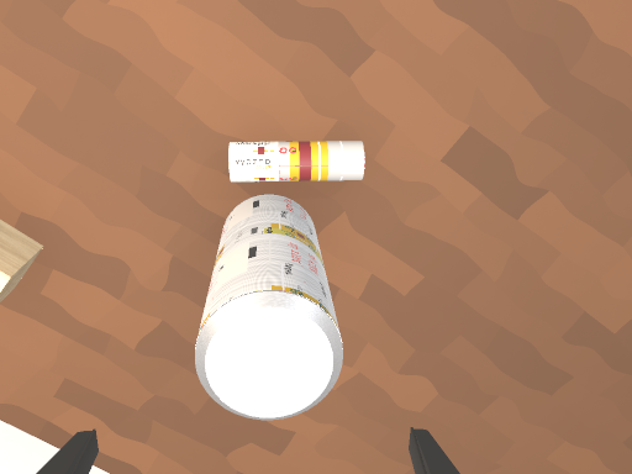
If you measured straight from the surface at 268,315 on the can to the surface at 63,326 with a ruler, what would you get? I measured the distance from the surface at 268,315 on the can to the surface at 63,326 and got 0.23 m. 0.23 m
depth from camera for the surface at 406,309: 0.41 m
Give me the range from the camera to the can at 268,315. 0.227 m
